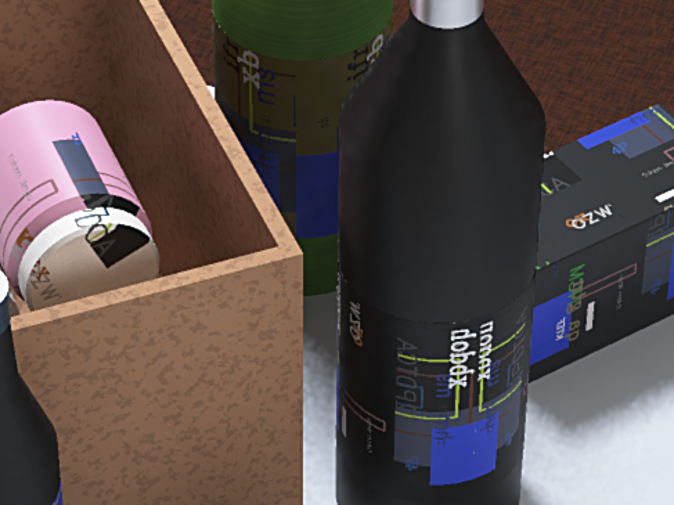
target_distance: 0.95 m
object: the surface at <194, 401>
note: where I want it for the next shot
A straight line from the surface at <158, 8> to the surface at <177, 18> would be 1.37 m long.
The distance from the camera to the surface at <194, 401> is 1.4 m.
